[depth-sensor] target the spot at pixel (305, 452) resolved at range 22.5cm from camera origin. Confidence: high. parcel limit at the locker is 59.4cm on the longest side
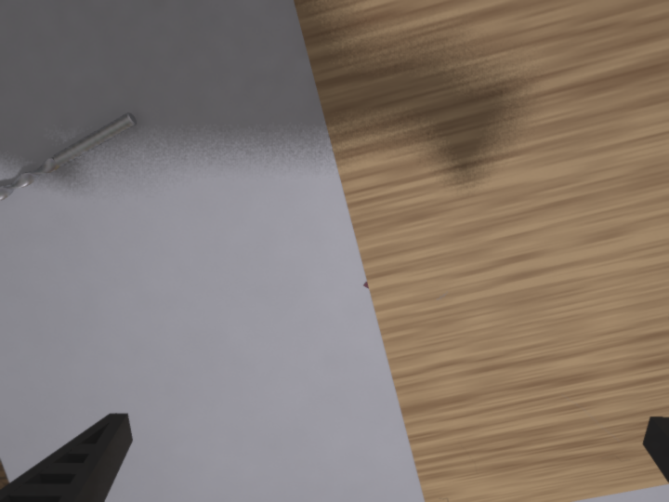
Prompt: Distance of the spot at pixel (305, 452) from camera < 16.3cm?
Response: No.

